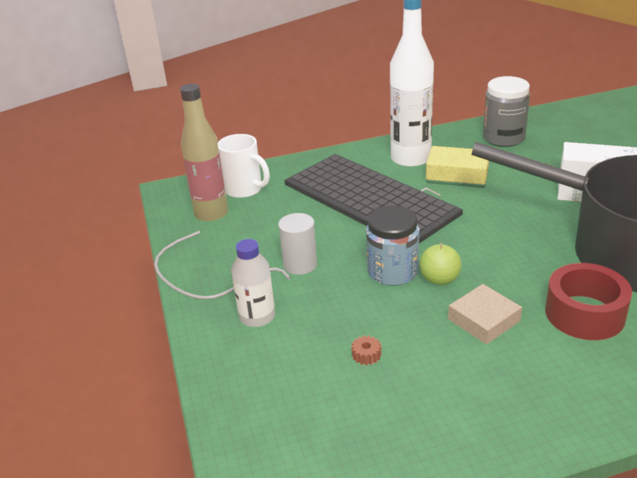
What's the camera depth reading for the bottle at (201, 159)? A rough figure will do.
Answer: 1.17 metres.
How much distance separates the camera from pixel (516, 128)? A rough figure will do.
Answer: 1.36 metres.
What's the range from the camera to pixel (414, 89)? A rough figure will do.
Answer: 1.26 metres.
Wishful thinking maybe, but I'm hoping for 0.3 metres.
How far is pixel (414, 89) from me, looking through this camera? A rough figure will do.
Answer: 1.26 metres.
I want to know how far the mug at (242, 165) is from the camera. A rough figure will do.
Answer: 1.26 metres.
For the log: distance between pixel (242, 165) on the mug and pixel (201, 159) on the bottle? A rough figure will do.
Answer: 0.11 metres.
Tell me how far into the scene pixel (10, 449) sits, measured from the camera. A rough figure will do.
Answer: 1.65 metres.
